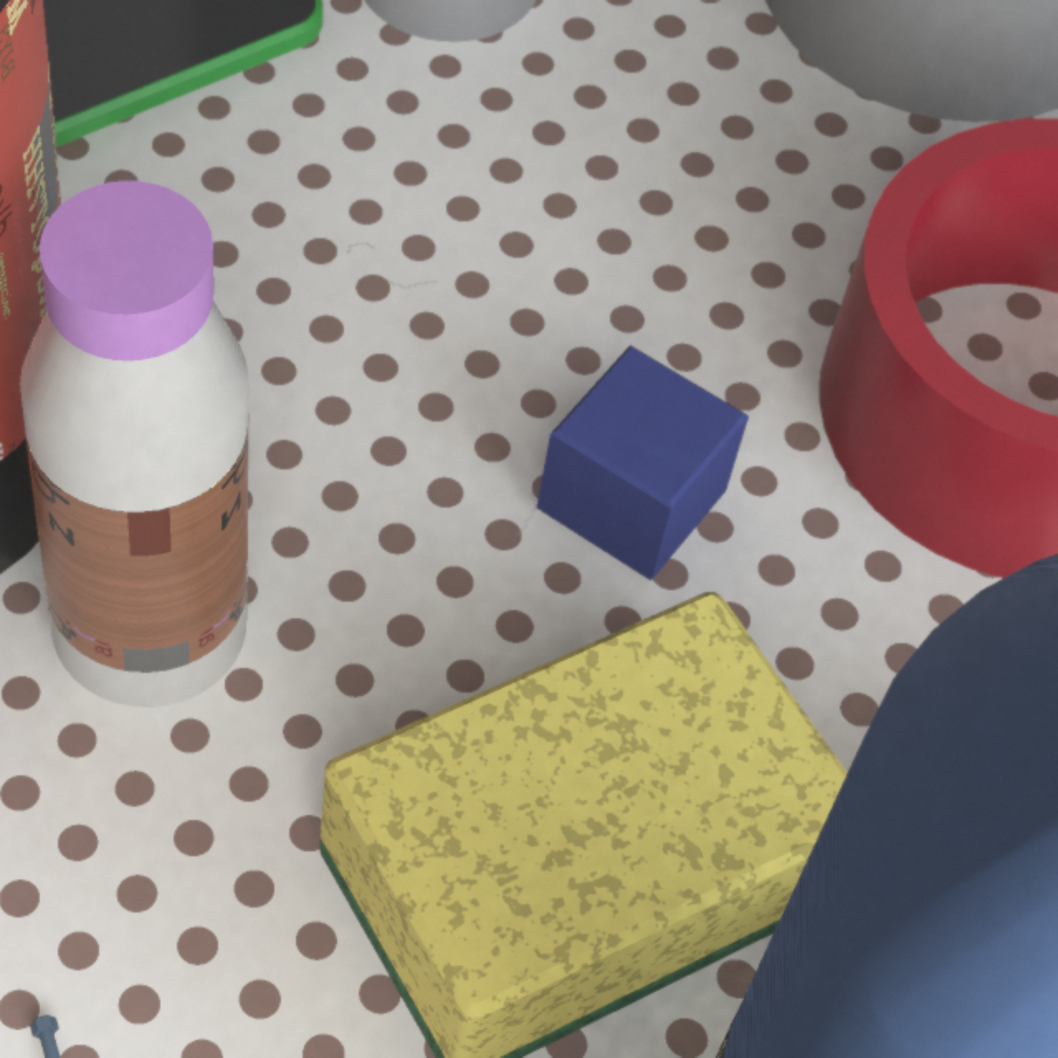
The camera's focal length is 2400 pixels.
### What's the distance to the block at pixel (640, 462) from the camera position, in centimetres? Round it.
~51 centimeters

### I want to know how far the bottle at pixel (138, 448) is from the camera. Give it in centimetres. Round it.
~43 centimeters

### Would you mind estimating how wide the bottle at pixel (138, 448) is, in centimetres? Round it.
~4 centimeters

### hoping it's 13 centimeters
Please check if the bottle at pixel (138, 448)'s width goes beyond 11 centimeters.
Nope

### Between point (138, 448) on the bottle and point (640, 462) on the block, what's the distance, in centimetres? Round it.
~13 centimeters

